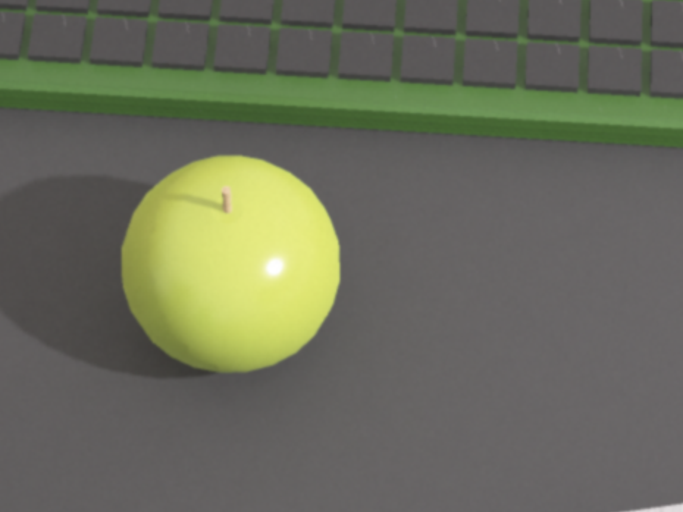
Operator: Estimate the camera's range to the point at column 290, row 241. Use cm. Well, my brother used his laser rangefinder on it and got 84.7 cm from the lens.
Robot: I'll go with the given 84.7 cm.
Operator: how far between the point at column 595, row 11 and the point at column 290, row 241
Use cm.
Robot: 16.2 cm
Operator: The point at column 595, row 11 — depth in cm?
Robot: Depth: 94.3 cm.
